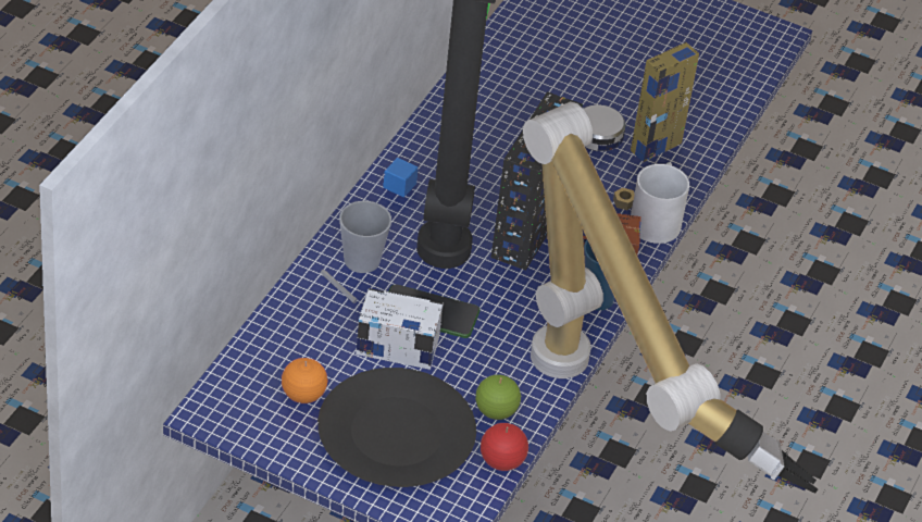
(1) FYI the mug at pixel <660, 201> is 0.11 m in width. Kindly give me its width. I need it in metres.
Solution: 0.11 m
